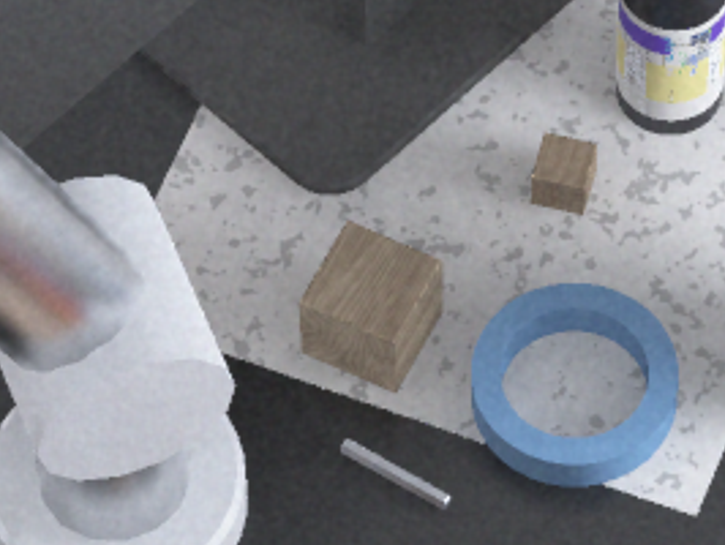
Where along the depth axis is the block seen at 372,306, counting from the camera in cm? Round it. About 303 cm
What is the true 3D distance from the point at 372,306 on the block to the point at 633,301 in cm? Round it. About 14 cm
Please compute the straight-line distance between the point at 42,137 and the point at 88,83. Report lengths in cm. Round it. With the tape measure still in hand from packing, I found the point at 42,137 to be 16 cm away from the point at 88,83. 16 cm
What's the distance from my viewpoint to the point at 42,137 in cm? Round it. About 324 cm
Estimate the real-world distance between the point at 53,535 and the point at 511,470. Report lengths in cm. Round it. About 25 cm
